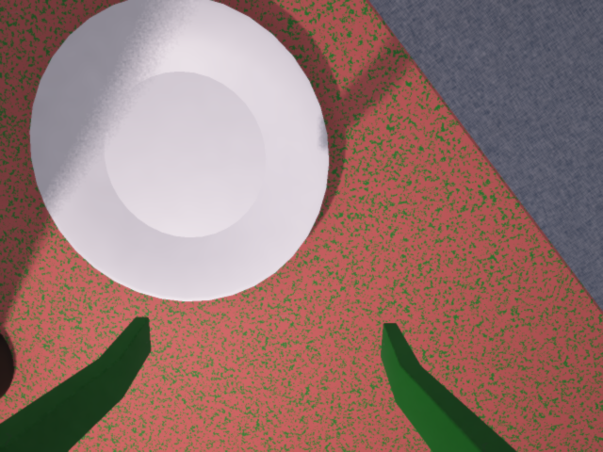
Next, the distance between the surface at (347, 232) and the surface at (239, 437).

around 188 millimetres

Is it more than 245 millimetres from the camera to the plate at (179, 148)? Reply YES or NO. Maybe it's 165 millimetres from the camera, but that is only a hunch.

YES

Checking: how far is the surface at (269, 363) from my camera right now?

around 334 millimetres

